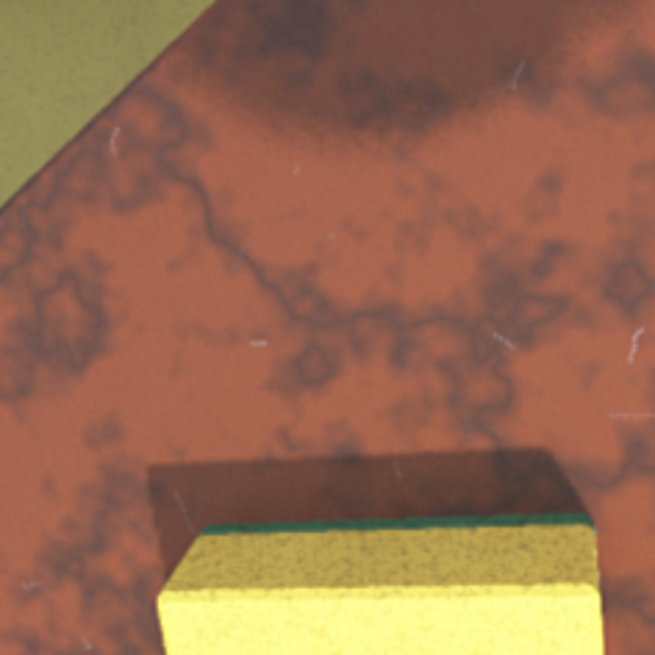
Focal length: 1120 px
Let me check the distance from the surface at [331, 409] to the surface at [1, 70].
approx. 89.1 cm

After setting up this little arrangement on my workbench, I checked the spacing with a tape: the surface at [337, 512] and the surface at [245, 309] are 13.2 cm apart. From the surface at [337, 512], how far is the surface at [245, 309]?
13.2 cm

